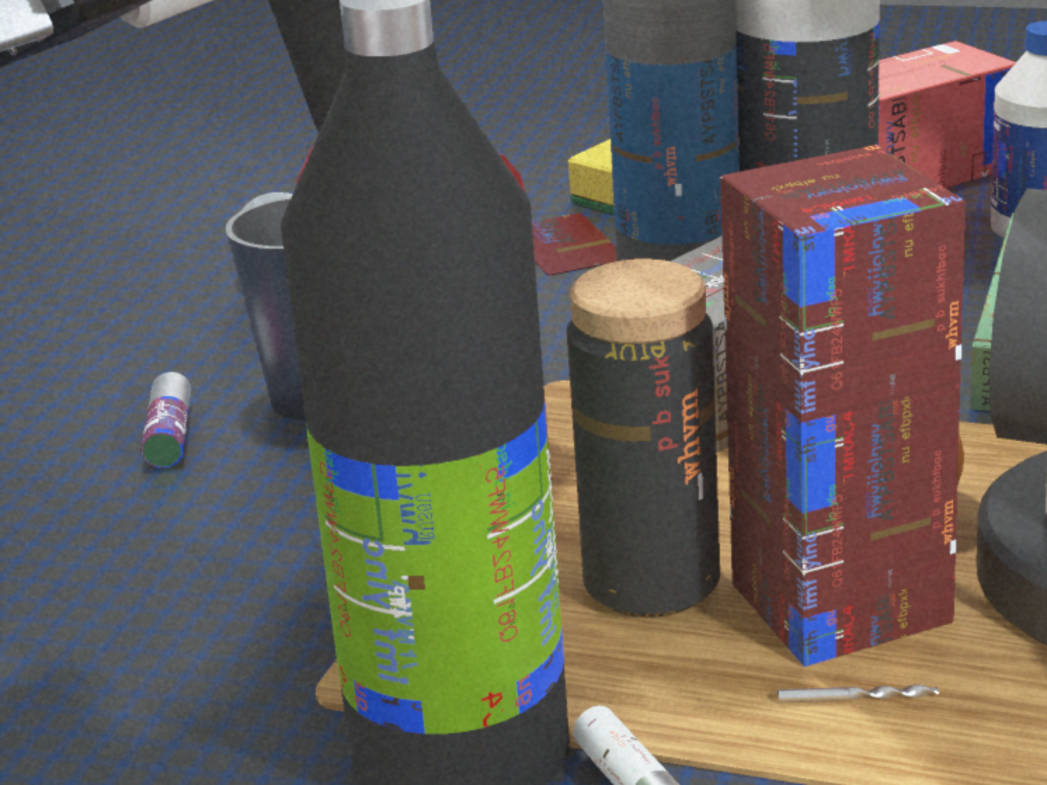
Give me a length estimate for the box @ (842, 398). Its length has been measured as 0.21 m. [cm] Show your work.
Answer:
True size ≈ 21.0 cm (your figure)
There's nothing to calculate: the length is 21.0 cm.
